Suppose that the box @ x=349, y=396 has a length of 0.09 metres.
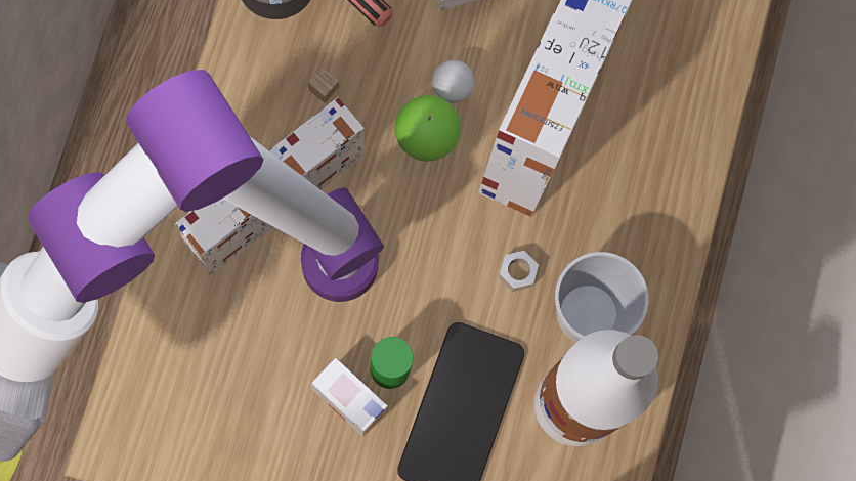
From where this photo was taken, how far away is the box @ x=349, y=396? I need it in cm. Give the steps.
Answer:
Physical span ≈ 9.0 cm (as stated)
Opposite edges: (322, 372), (376, 422)
Apparent span = √((376 - 322)² + (422 - 372)²) = 74 px
Focal length ≈ 1500 px
Distance from the camera = focal length × physical span / apparent span = 1500 × 9.0 / 74 = 182.4 cm
